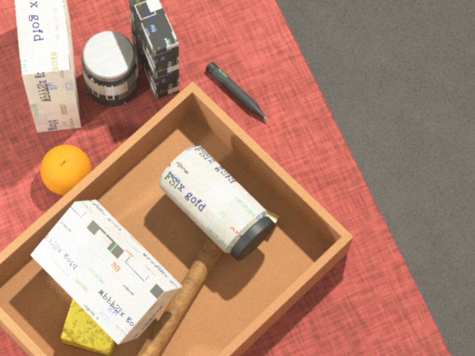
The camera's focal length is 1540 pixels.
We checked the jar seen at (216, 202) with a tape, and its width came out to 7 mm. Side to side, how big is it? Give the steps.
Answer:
7 mm can't be right, so I'll go by the picture.
Distance from the camera: about 198.6 cm
Endpoints: (196, 223), (236, 182)
Apparent size = sqrt((236 - 196)^2 + (223 - 182)^2) = 57 px
Real size = distance from the camera * apparent size / focal length = 198.6 * 57 / 1540 = 7.4 cm
